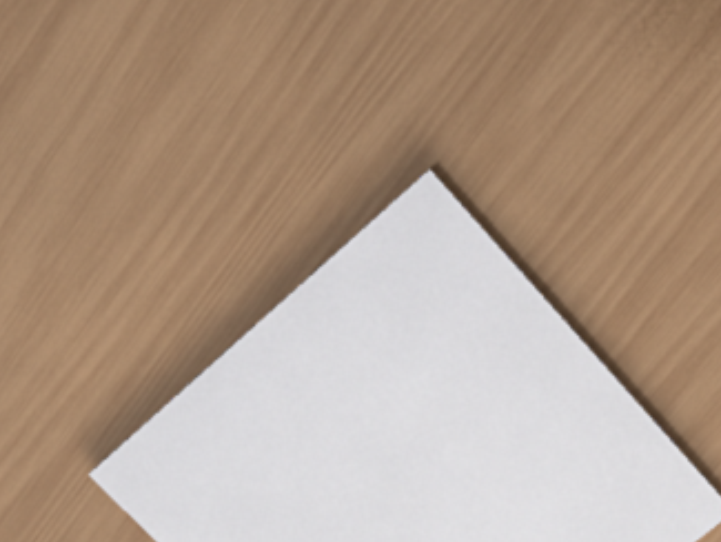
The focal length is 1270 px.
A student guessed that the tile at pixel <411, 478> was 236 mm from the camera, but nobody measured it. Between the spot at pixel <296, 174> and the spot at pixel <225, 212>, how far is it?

17 mm

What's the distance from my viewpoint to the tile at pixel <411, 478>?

277 mm

